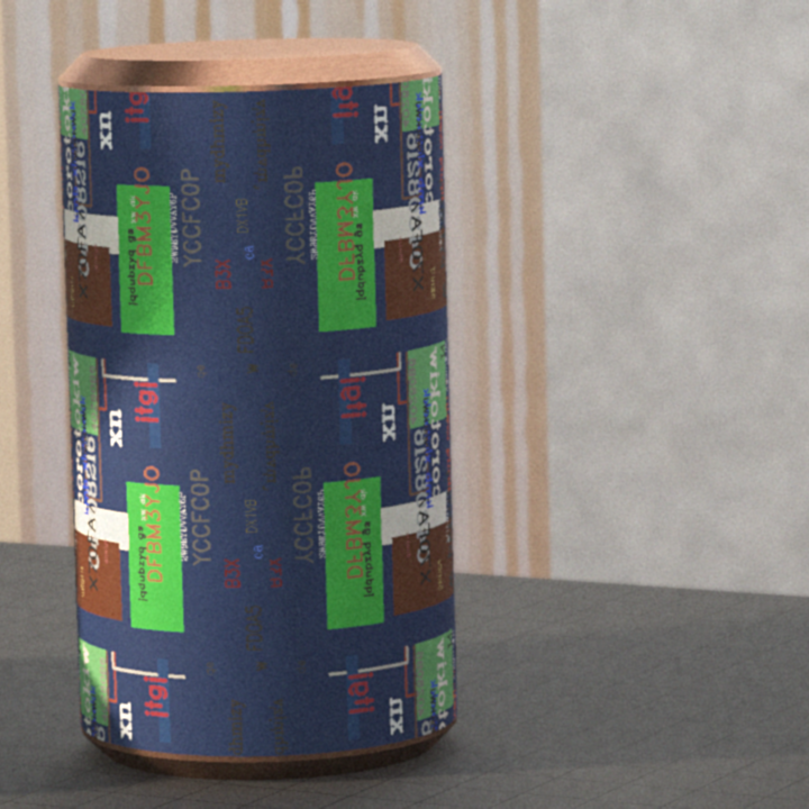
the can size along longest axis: 127 mm
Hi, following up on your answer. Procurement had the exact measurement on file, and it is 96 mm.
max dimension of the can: 96 mm
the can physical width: 49 mm
